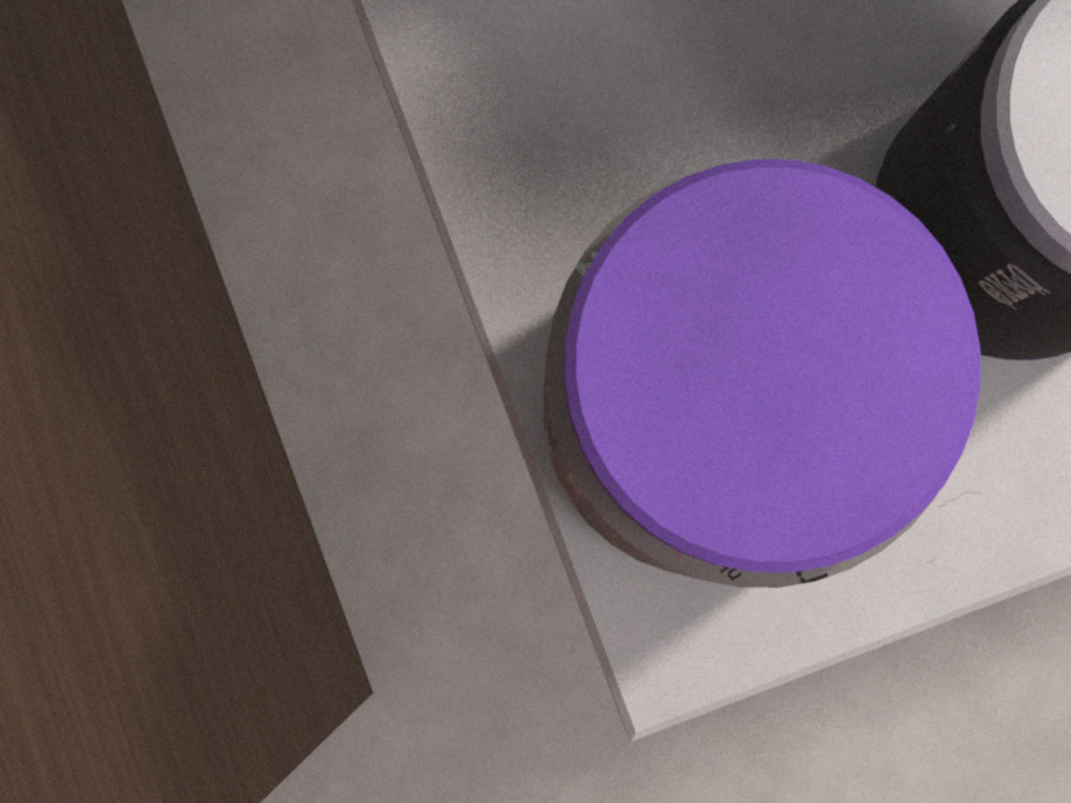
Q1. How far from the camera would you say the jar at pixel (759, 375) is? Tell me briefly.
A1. Somewhere near 29.5 cm.

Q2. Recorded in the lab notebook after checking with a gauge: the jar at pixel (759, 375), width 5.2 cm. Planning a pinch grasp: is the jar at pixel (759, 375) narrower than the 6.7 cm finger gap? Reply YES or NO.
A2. YES

